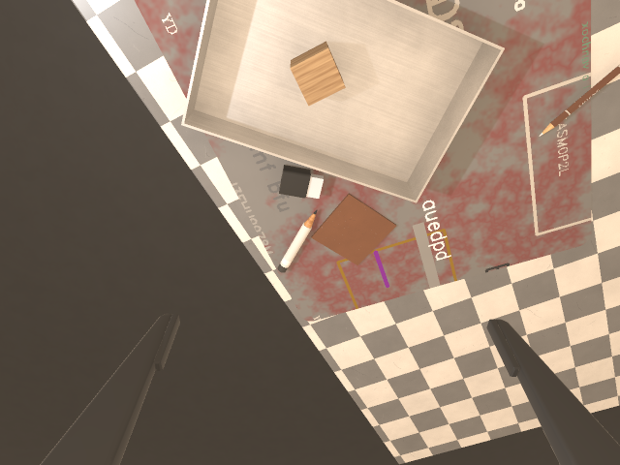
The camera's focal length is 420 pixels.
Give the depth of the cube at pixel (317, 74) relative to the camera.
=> 0.355 m
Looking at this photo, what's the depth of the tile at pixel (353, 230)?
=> 0.484 m
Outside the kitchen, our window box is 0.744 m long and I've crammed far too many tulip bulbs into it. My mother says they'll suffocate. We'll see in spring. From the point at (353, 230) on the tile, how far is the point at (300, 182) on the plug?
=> 0.092 m
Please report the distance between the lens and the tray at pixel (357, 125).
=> 0.416 m
